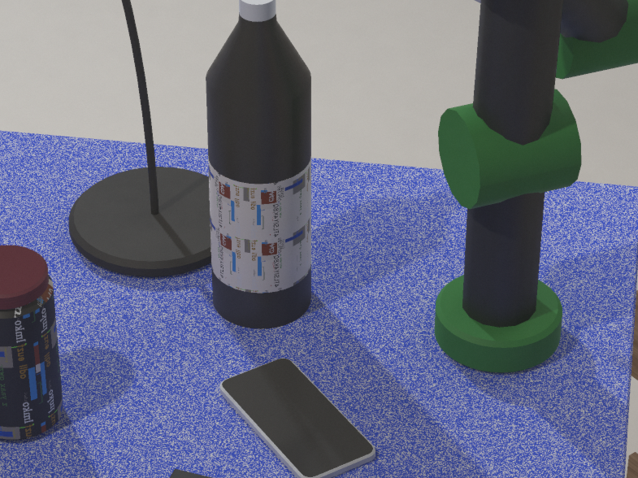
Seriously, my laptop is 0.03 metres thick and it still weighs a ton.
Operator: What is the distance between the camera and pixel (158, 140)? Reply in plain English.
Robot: Measured from the camera, pixel (158, 140) is 3.9 metres away.
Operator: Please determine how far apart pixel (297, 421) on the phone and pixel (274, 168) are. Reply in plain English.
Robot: The 3D distance between pixel (297, 421) on the phone and pixel (274, 168) comes to 0.21 metres.
